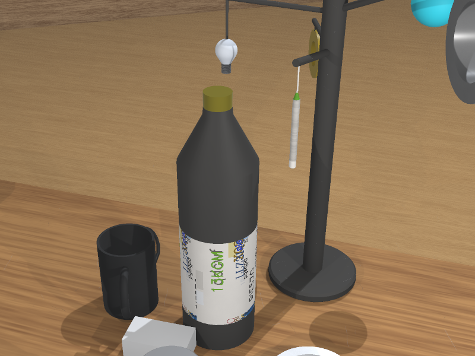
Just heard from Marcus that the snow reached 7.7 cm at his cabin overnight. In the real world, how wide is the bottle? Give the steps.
Depth: about 71.0 cm
Opposite edges: (179, 217), (257, 217)
Size in the image = 257 - 179 = 78 px
Focal length: about 660 px
Actual size = depth * size in the image / focal length = 71.0 * 78 / 660 = 8.4 cm
